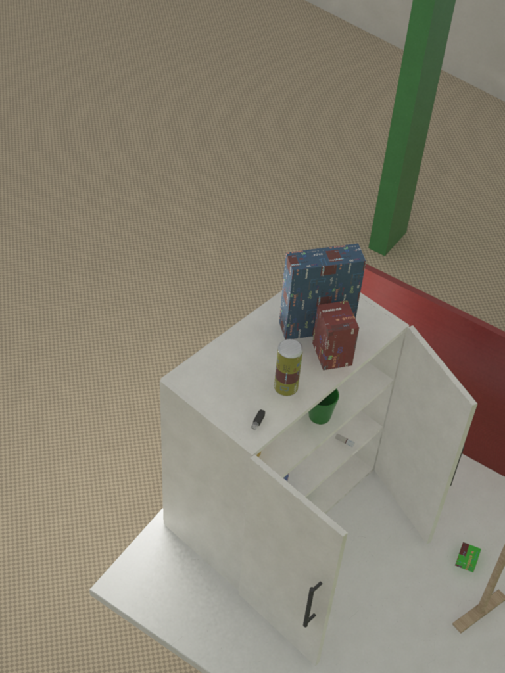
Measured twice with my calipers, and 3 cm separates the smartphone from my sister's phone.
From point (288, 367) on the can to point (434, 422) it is 46 cm.
